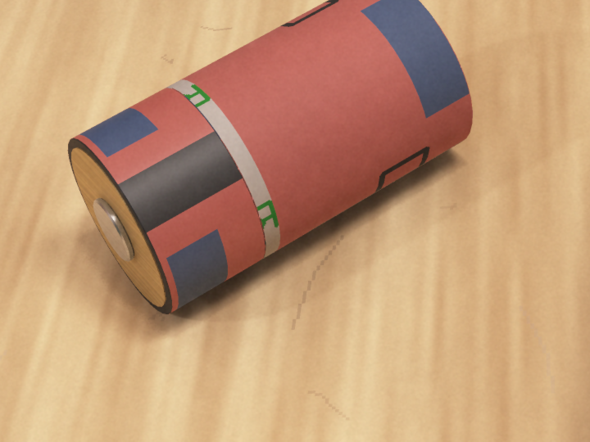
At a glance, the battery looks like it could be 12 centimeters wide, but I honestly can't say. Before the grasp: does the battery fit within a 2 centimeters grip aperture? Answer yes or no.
no
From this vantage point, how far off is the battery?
Somewhere near 27 centimeters.
